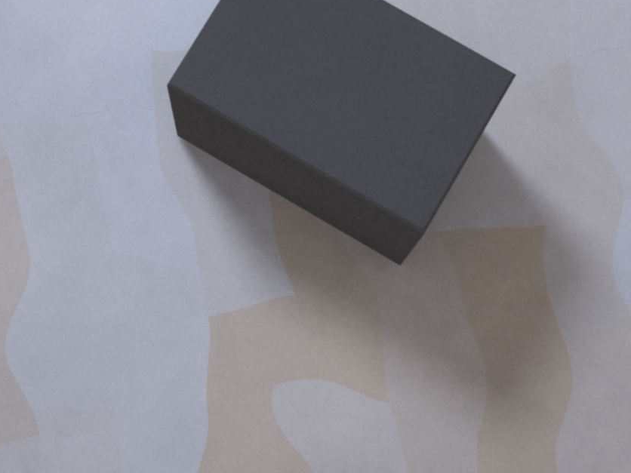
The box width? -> 0.074 m
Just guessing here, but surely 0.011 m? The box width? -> 0.074 m
